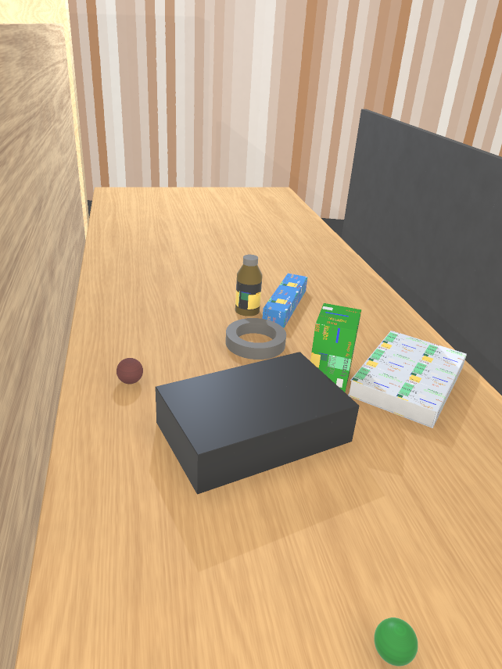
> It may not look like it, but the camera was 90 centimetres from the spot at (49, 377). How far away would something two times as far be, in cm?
180 centimetres.
